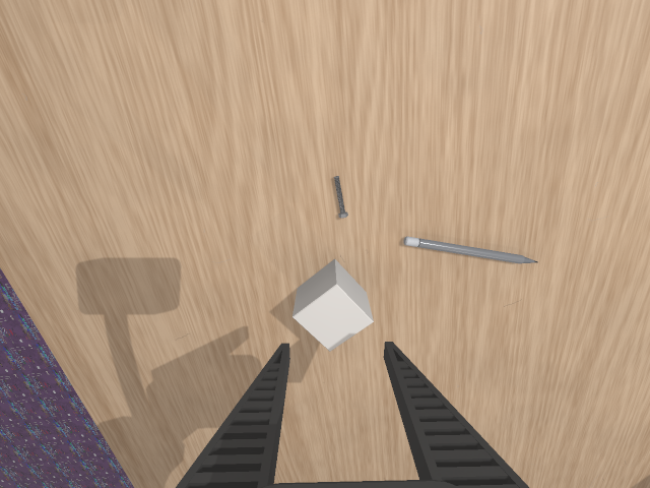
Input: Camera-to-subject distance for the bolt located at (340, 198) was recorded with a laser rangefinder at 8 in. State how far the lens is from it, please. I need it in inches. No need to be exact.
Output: 8 in
